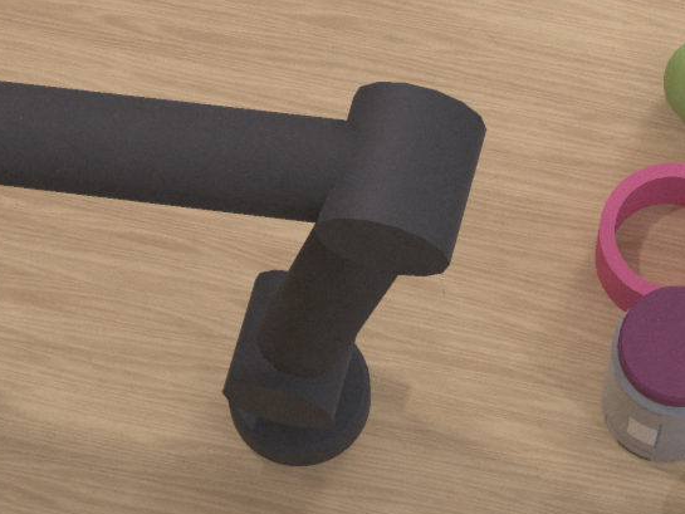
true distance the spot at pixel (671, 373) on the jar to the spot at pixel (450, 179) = 35 centimetres
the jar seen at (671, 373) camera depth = 172 centimetres
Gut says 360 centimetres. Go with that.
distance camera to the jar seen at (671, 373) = 172 centimetres
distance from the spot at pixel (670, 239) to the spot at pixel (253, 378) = 33 centimetres
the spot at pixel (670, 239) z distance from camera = 189 centimetres
